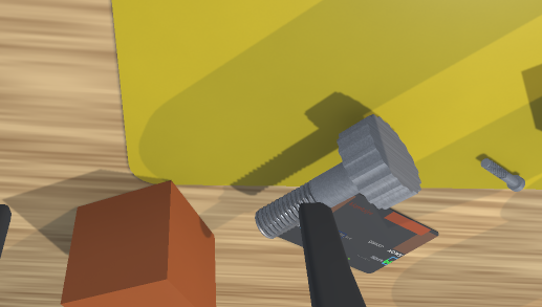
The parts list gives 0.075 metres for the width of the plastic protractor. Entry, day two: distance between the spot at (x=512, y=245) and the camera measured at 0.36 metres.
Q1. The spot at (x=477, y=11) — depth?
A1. 0.226 metres.

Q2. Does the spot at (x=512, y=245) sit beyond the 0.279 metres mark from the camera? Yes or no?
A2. Yes.

